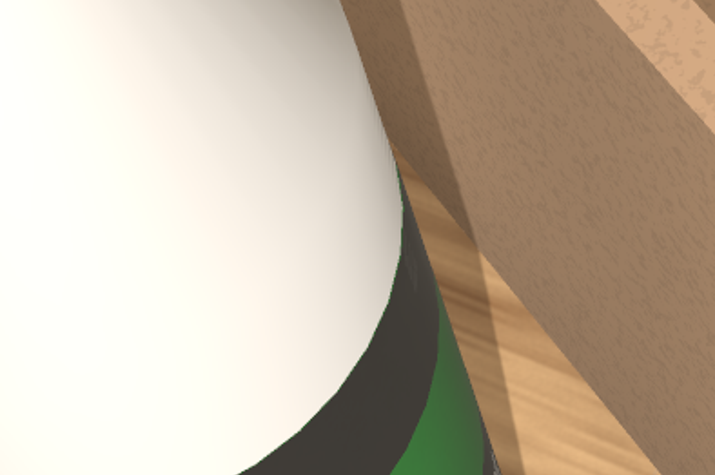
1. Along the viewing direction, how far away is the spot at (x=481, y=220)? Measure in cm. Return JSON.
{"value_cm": 48.1}
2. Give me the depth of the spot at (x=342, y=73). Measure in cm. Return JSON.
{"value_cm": 34}
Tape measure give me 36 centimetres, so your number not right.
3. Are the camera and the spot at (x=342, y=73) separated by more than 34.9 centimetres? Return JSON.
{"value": true}
